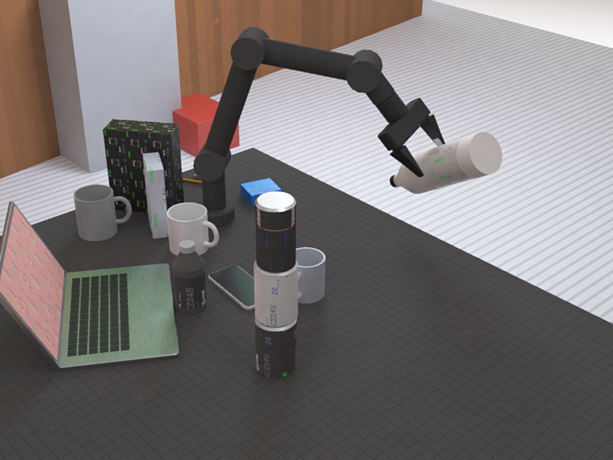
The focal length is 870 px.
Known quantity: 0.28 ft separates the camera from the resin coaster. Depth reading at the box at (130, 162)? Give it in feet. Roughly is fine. About 7 ft.
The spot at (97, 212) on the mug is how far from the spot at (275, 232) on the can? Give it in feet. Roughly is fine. roughly 2 ft
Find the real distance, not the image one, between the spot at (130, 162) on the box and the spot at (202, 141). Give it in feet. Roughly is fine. It's about 8 ft.
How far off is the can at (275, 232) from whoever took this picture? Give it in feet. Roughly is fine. That's 5 ft.
